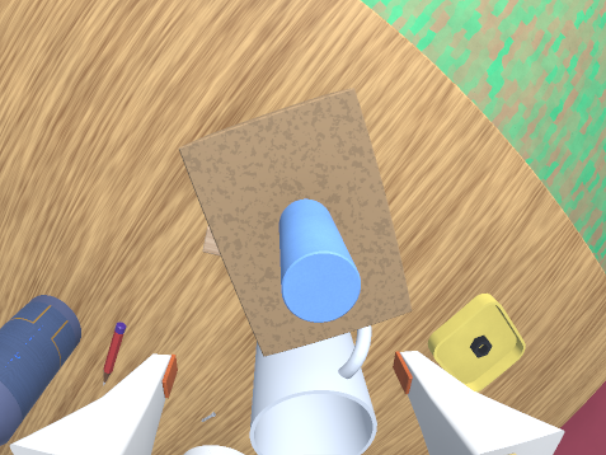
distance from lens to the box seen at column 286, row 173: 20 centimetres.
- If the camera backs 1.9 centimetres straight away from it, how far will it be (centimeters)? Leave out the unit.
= 21.9
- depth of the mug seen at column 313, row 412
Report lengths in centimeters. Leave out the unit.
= 31.4
